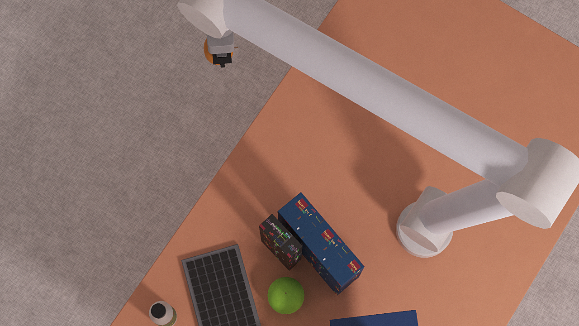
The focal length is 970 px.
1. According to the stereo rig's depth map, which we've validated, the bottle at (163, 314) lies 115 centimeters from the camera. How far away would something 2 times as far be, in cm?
230
